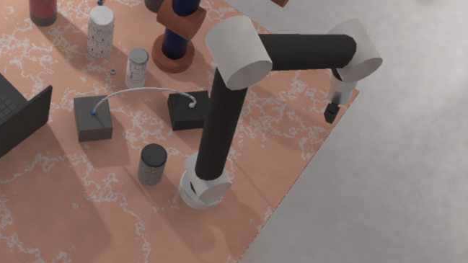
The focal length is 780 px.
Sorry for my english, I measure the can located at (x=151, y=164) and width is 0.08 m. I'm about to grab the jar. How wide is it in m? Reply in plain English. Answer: 0.08 m
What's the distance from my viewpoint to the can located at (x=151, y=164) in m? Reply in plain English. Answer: 2.46 m.
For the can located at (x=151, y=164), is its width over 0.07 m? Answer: yes
